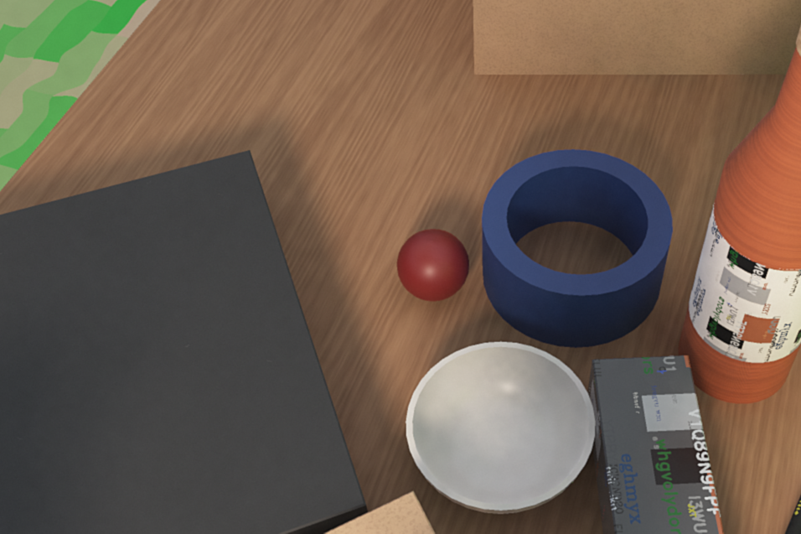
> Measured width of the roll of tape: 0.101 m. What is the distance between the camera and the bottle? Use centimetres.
44.2 cm.
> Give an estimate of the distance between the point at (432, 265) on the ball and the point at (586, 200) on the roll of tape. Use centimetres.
10.9 cm.
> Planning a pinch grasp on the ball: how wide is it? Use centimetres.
4 cm.
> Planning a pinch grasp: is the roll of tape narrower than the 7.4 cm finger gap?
No.
